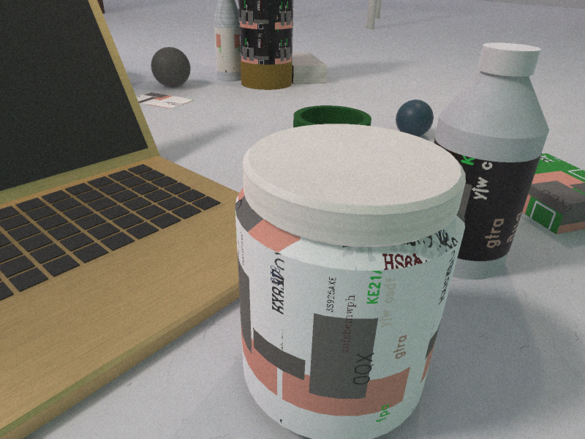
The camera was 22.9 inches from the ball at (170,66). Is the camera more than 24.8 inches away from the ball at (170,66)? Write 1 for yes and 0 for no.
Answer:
0
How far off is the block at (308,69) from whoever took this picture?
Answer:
Depth: 25.3 inches.
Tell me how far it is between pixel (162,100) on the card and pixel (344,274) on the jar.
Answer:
It comes to 19.7 inches.
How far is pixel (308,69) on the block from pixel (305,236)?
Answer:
Straight line: 22.5 inches.
